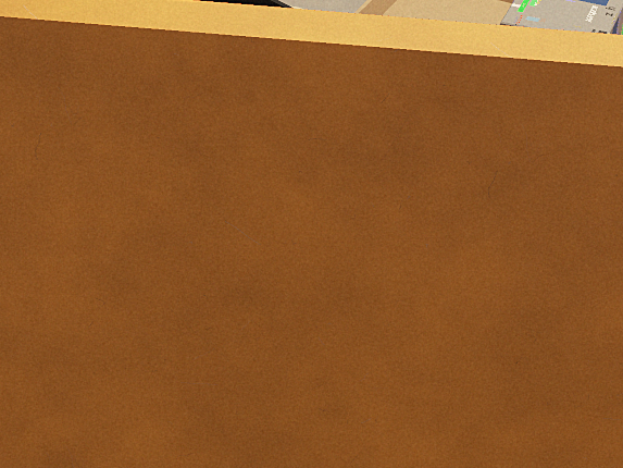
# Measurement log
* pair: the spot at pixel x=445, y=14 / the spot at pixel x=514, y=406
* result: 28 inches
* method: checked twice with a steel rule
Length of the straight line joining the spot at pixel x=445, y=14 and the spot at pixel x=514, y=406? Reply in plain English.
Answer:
Straight line: 28 inches.
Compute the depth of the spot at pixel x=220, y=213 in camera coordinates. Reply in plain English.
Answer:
The camera is 19 inches from the spot at pixel x=220, y=213.
